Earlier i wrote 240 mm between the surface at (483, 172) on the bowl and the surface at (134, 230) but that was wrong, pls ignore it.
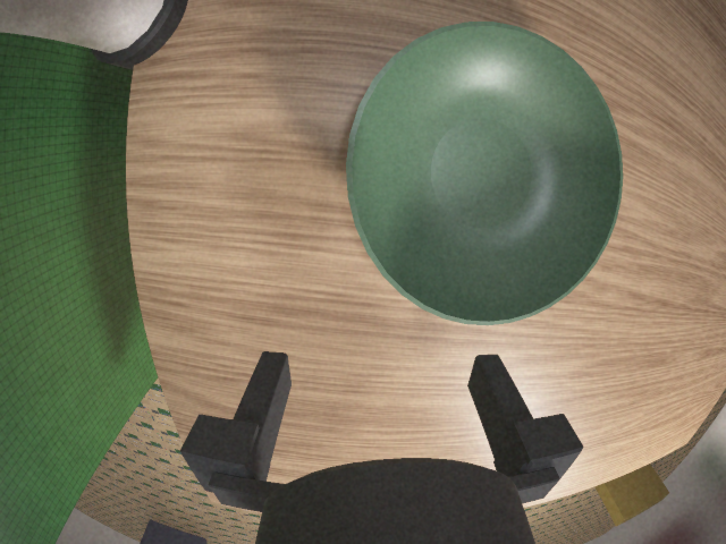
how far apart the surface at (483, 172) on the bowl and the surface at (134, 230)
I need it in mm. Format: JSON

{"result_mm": 268}

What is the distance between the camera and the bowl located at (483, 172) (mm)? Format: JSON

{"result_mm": 191}

